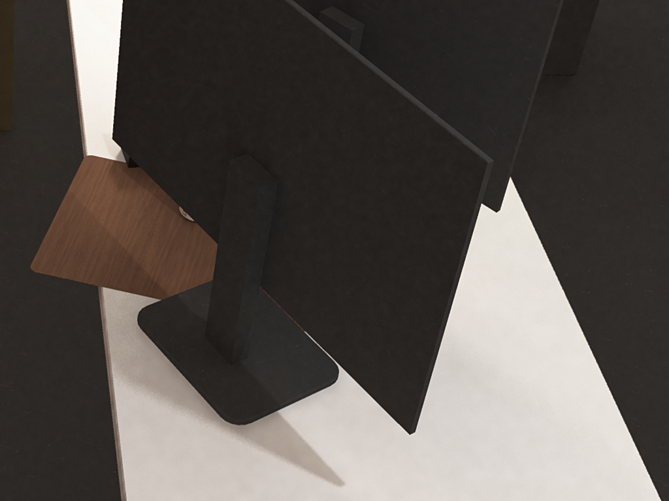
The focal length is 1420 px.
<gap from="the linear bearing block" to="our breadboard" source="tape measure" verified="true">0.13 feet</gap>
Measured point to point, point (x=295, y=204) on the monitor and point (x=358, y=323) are 0.5 feet apart.
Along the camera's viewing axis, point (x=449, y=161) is 4.3 feet out.
